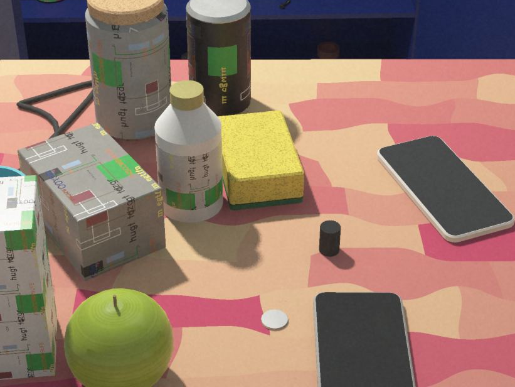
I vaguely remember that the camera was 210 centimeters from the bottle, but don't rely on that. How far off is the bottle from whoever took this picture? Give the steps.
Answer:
Real size ≈ 13.5 cm
Opposite edges: (187, 80), (190, 221)
Size in the image = √((190 - 187)² + (221 - 80)²) = 141 px
Focal length ≈ 1100 px
Depth = focal length · real size / size in the image = 1100 · 13.5 / 141 = 105.3 cm
